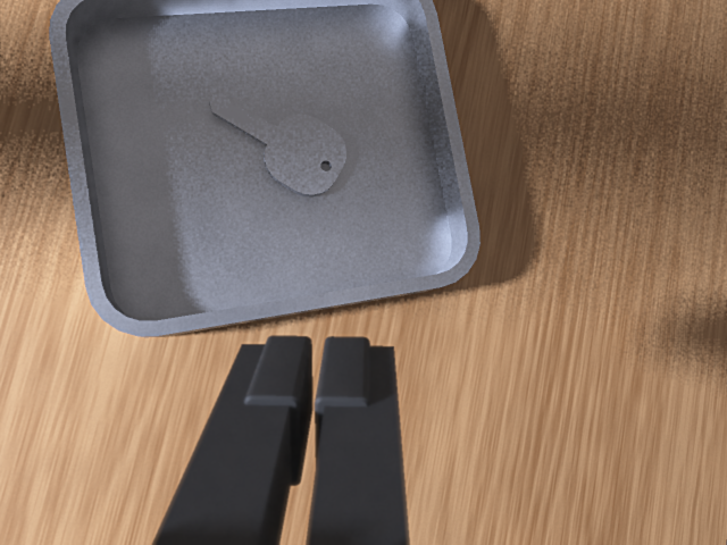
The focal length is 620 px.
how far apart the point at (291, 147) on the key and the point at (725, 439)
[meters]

around 0.211 meters

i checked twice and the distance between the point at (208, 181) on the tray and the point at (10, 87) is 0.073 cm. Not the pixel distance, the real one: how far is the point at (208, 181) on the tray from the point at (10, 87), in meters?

Roughly 0.073 meters. The 0.073 cm figure must have the wrong number or unit.

